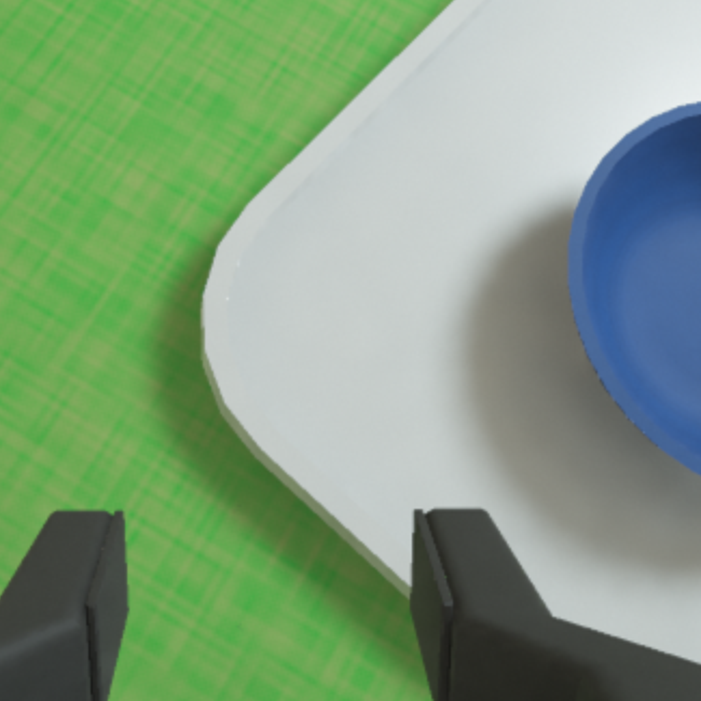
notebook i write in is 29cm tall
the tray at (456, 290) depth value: 22.5cm
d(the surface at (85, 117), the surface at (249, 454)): 8.6cm
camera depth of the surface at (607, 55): 24.8cm
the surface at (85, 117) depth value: 22.2cm
